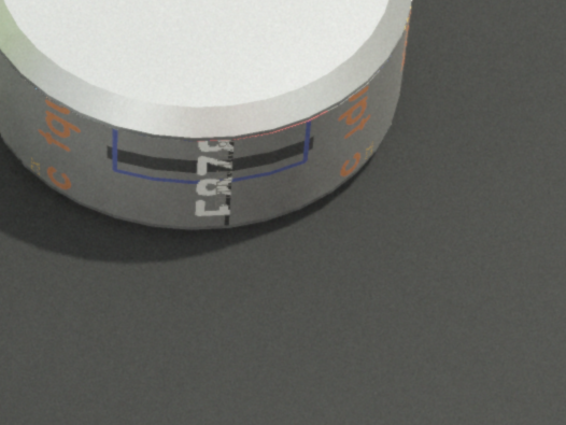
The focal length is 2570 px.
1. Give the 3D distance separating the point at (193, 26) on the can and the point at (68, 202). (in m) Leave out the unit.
0.045
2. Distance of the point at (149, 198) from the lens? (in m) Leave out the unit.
0.489
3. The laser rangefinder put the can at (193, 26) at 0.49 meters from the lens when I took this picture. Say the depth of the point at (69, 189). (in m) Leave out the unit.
0.5
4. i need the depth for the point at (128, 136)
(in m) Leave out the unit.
0.48
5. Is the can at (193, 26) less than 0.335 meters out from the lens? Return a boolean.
False
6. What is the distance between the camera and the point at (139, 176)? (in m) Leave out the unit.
0.488
